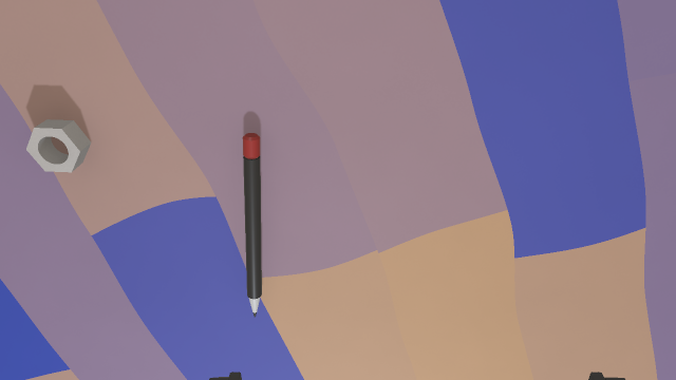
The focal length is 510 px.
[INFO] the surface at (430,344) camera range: 26.4 centimeters
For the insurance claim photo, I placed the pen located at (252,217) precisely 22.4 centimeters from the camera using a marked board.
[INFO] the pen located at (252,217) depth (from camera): 22.4 centimeters
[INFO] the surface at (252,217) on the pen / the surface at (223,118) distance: 4.5 centimeters
